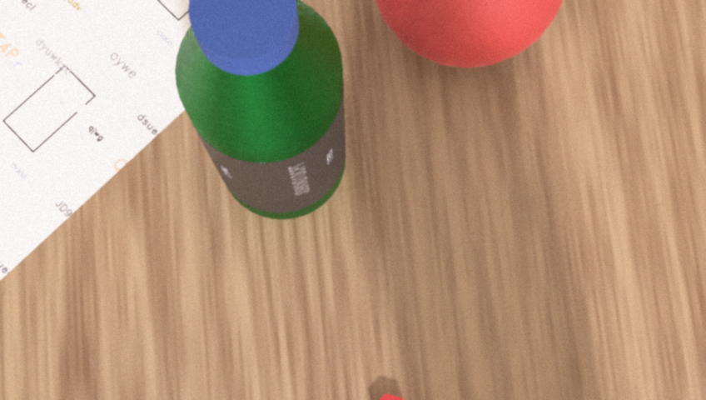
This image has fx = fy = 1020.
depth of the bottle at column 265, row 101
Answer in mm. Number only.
306
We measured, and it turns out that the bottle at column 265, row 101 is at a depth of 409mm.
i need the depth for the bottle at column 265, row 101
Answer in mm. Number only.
409
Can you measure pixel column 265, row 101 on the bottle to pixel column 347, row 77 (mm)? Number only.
196
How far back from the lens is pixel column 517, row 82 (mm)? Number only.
599
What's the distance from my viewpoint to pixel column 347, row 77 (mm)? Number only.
599
